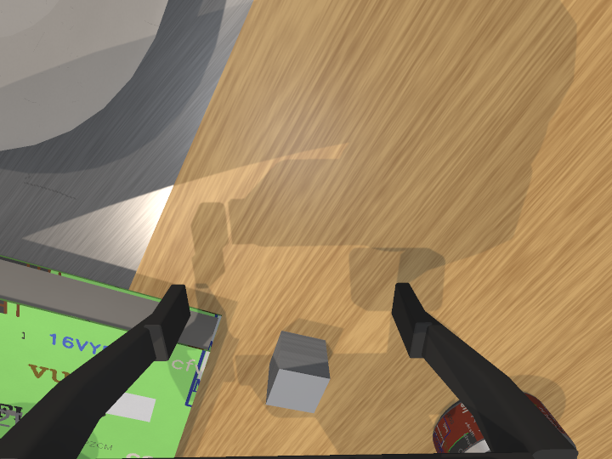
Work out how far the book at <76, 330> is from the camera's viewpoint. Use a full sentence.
Seen from the camera, the book at <76, 330> lies at a depth of 15.1 cm.
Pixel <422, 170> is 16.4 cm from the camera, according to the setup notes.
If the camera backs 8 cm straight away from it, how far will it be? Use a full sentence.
Going by the figure you gave, it's 24.4 cm.
